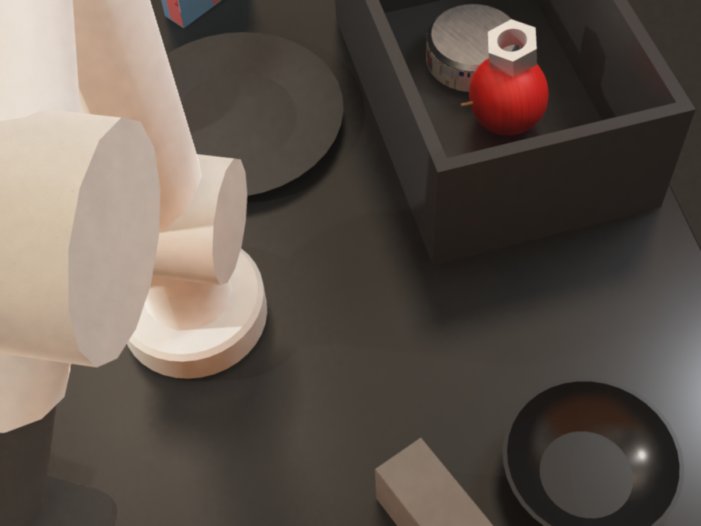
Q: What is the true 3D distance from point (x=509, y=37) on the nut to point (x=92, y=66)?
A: 43.6 centimetres
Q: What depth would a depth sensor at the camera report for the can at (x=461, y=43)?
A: 93.1 centimetres
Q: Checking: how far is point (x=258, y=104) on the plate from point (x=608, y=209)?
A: 32.5 centimetres
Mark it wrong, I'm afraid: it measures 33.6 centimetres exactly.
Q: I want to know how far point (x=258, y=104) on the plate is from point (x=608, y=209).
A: 33.6 centimetres
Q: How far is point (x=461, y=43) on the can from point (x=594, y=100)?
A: 13.3 centimetres
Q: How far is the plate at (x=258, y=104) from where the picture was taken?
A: 97.8 centimetres
